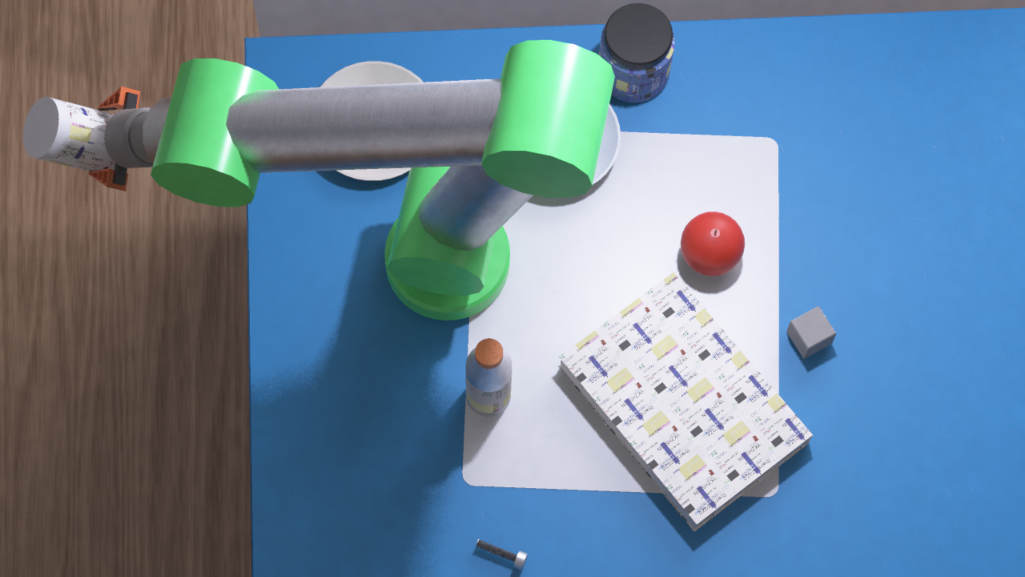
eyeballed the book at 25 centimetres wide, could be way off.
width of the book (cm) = 17
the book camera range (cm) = 270
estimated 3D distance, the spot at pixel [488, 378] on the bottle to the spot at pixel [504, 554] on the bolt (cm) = 20
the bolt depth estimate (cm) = 266
